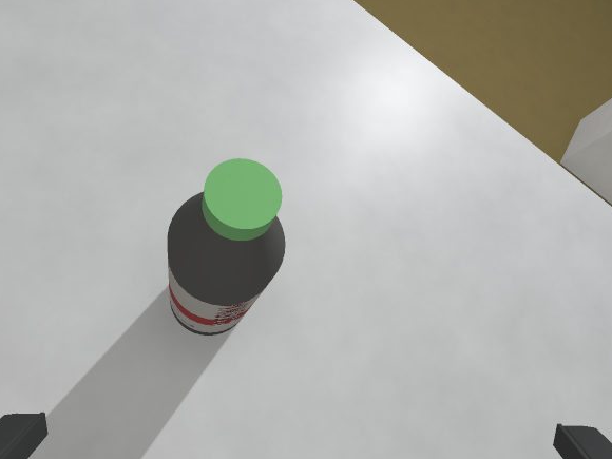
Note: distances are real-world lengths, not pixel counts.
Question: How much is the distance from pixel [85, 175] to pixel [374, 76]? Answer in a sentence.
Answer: My estimate is 0.29 m.

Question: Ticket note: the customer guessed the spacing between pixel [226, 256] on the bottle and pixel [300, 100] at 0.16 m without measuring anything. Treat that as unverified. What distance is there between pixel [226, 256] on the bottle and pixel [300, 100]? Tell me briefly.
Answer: roughly 0.269 m

